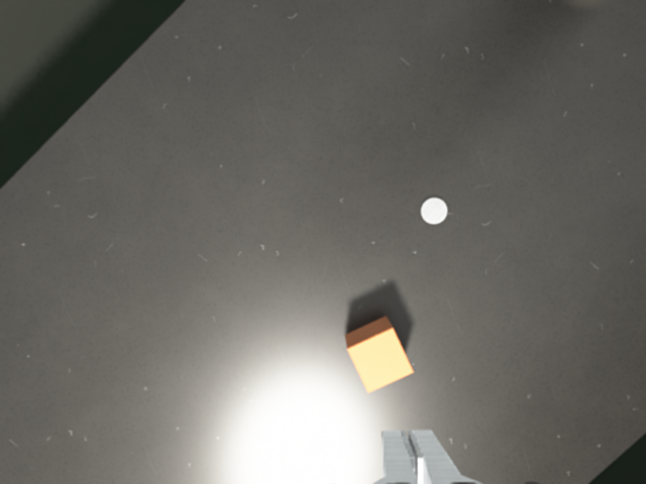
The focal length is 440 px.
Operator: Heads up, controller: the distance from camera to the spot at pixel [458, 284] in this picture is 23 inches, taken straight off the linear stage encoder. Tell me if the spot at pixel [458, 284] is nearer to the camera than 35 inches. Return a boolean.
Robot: True
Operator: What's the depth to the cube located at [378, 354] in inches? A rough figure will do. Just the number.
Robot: 21
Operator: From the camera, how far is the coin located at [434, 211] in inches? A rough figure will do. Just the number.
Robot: 23
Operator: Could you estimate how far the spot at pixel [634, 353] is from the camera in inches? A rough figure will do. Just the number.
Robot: 23
